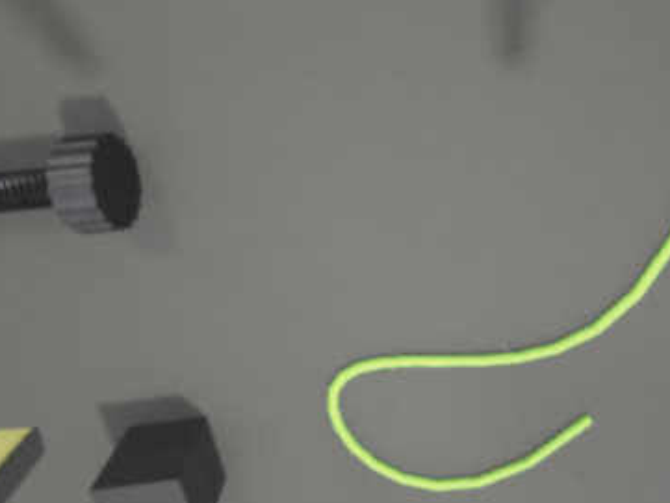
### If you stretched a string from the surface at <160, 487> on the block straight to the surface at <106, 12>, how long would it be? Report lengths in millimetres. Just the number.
148

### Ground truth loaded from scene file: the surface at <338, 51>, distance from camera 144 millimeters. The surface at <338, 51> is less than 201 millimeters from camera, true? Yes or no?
Yes.

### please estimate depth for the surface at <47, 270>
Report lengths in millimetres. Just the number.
177

